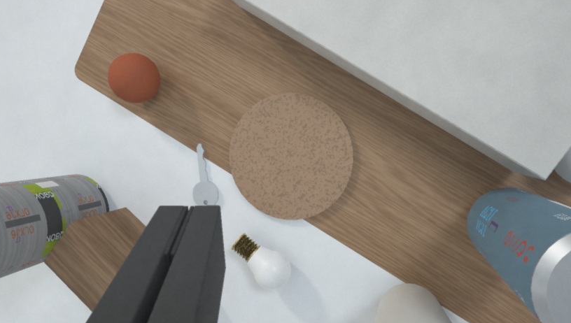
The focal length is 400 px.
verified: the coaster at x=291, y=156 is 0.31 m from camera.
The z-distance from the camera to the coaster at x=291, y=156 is 0.31 m.
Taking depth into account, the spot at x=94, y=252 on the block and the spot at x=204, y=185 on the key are 0.094 m apart.
